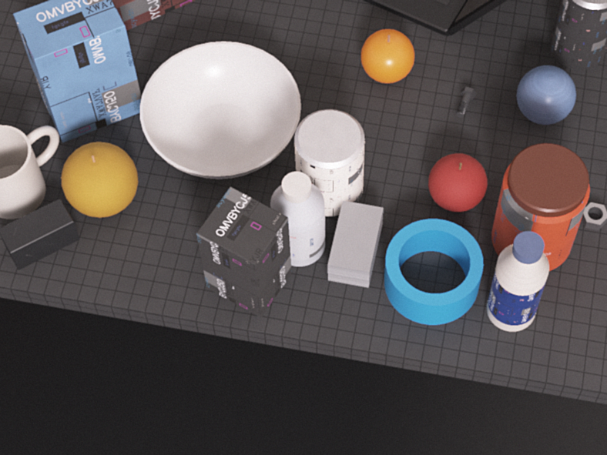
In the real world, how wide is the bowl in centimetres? 18cm
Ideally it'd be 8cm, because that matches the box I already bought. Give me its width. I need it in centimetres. 18cm
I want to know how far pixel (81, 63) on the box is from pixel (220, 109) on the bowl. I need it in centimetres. 19cm
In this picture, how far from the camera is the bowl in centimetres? 154cm
